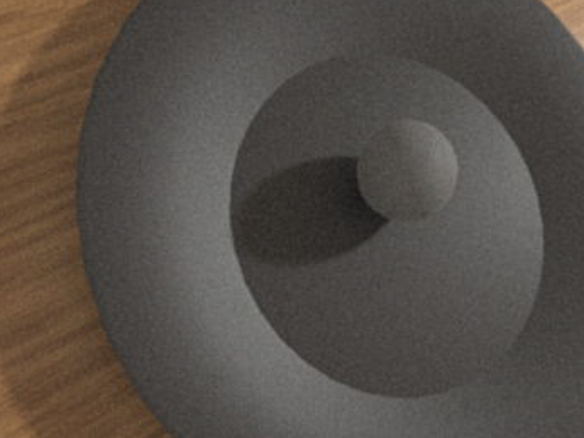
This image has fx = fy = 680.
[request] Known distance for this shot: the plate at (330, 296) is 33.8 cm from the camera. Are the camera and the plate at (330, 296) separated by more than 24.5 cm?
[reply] Yep.
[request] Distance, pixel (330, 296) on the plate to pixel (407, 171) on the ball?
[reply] 7.3 cm.
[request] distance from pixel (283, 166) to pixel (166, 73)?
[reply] 6.9 cm.
